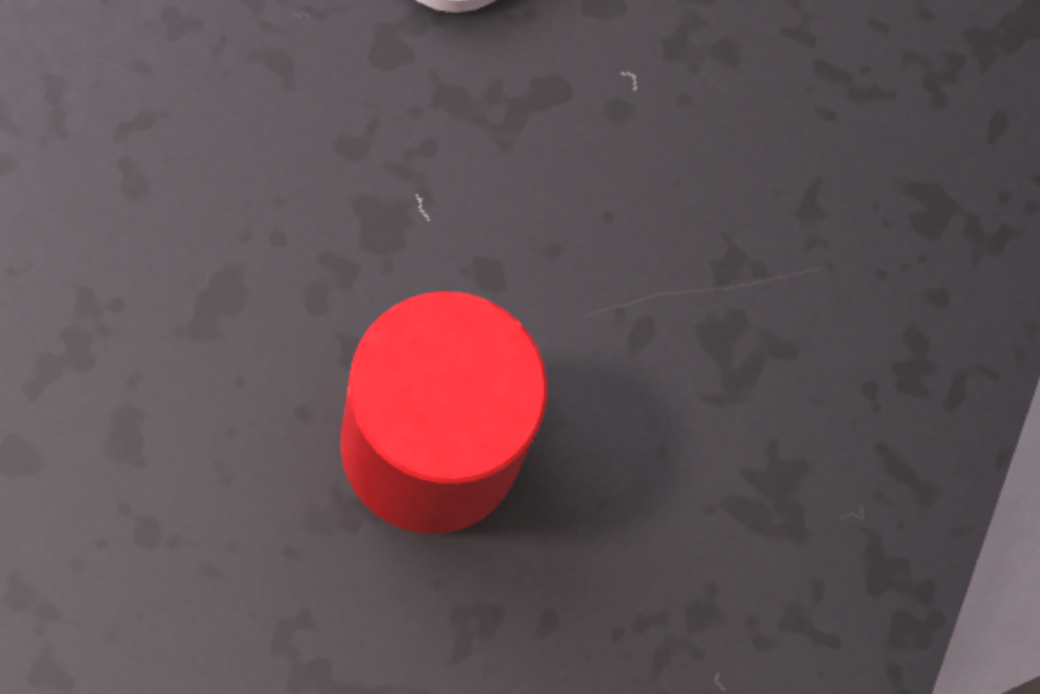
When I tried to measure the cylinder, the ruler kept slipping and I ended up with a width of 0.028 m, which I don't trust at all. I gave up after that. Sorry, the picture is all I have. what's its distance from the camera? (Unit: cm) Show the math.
Physical span ≈ 2.7 cm
Opposite edges: (352, 372), (527, 452)
Span in the image = √((527 − 352)² + (452 − 372)²) = 192 px
Focal length ≈ 2420 px
Distance = focal length × physical span ÷ span in the image = 2420 × 2.7 ÷ 192 = 34.0 cm
